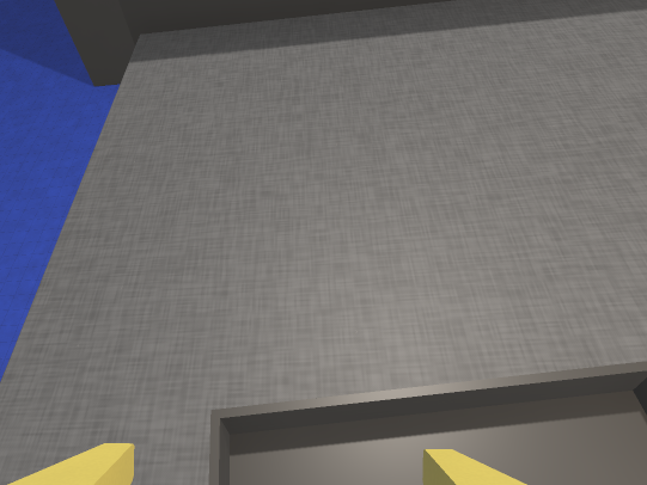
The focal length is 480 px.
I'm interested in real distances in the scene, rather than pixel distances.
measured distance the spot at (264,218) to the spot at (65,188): 1.614m.
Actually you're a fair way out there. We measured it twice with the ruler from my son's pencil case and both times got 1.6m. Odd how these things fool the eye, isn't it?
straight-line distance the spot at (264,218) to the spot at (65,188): 1.6m.
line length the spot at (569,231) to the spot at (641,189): 0.07m.
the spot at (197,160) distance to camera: 0.412m.
